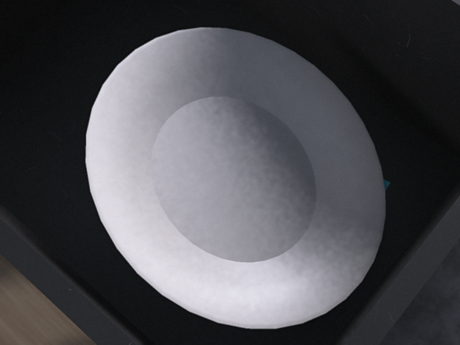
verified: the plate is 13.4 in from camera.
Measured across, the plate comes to 6.4 in.
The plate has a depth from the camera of 13.4 in.
